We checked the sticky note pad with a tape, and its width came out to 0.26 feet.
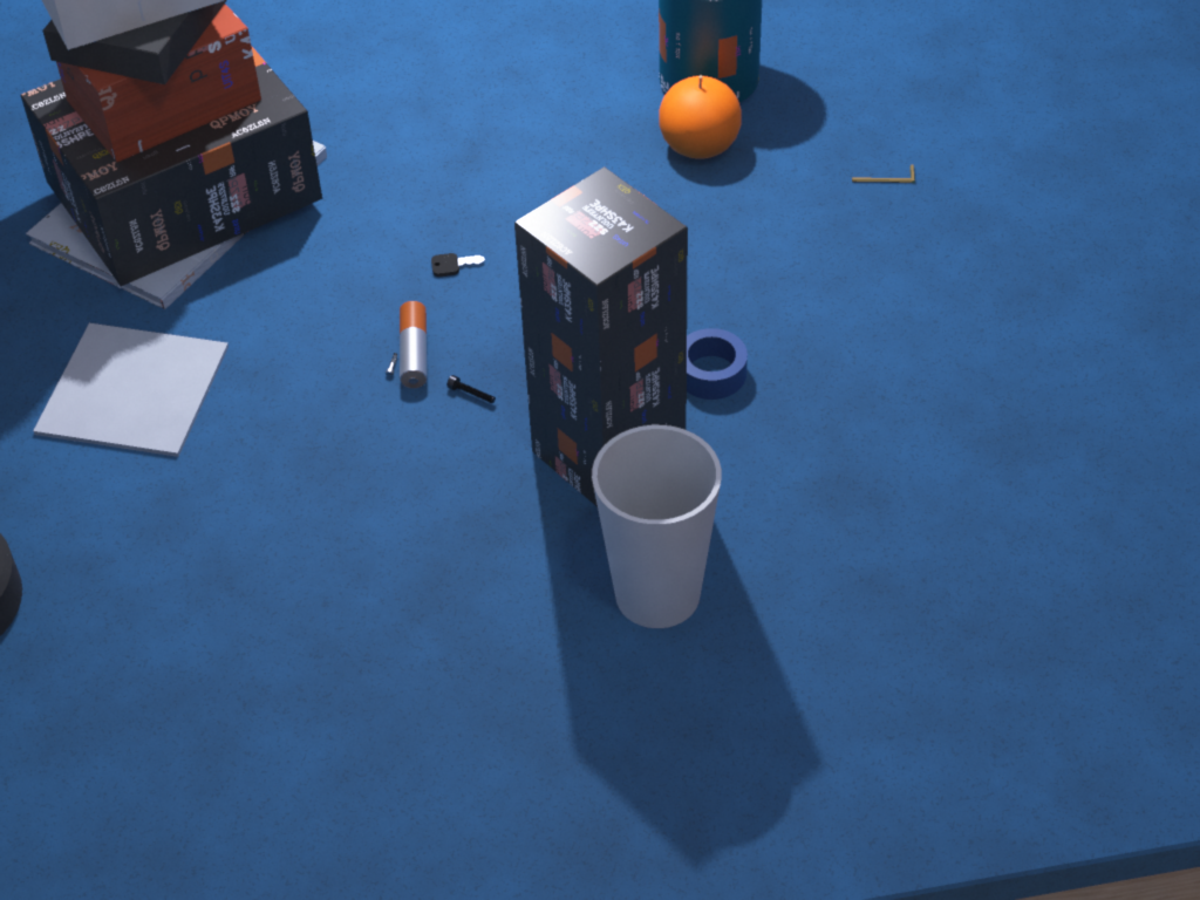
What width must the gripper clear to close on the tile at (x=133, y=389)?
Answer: Roughly 0.3 feet.
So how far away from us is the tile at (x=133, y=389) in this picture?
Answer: Roughly 4.6 feet.
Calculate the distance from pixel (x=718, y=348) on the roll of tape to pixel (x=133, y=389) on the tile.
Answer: Roughly 1.3 feet.
